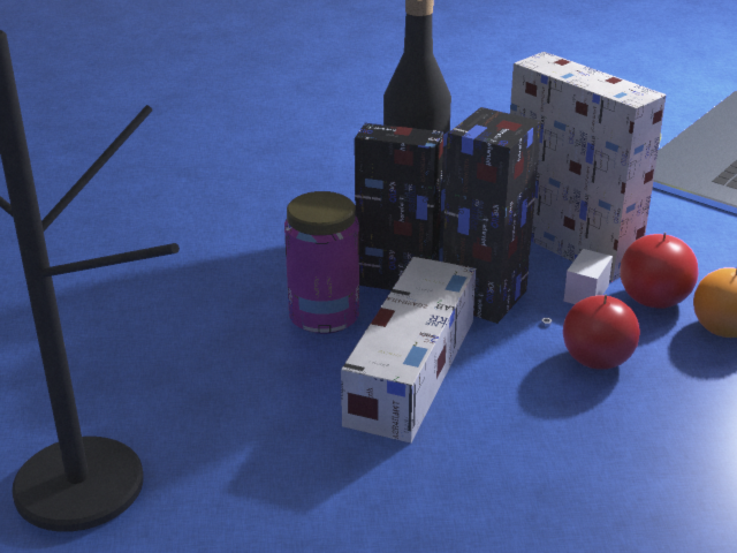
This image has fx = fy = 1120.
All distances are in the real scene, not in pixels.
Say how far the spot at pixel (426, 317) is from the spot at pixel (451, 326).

0.03 metres

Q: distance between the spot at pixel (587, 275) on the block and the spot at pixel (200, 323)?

0.42 metres

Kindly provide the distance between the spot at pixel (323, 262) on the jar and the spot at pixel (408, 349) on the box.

0.14 metres

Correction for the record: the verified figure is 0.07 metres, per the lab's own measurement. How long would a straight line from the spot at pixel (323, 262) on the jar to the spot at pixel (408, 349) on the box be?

0.07 metres

